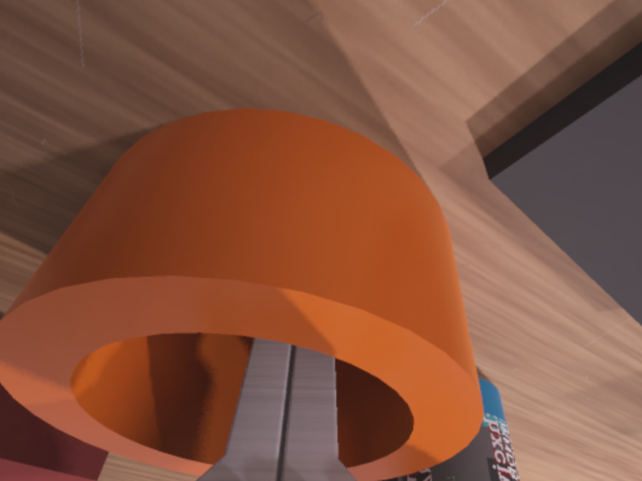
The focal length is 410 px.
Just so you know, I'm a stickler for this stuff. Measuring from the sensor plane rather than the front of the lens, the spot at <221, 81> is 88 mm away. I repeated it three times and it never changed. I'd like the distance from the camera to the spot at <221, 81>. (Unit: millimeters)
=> 88 mm
